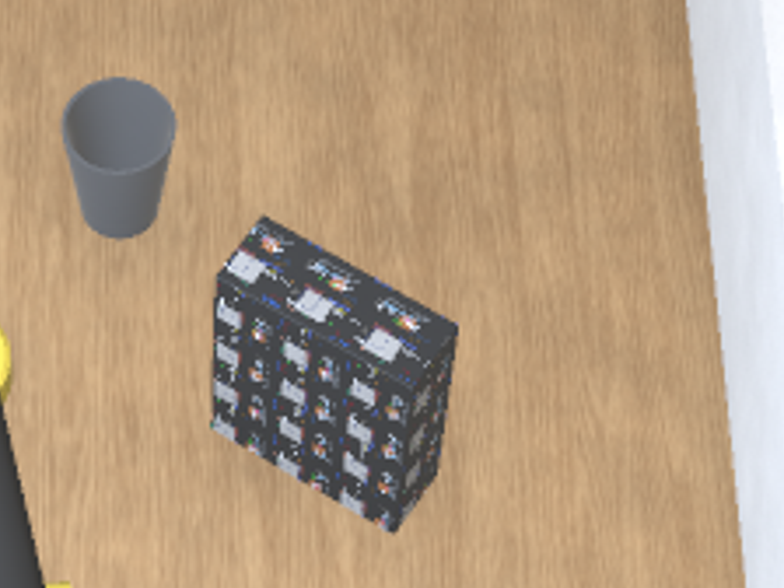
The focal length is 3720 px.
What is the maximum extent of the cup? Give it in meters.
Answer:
~0.11 m
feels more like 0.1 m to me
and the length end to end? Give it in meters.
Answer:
~0.11 m
